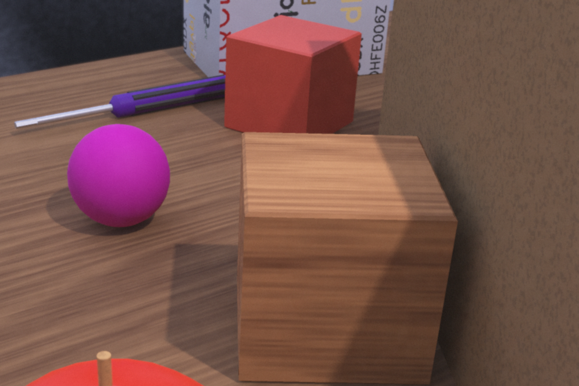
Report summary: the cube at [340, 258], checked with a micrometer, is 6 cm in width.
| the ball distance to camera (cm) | 33 |
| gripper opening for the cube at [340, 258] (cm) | 6 |
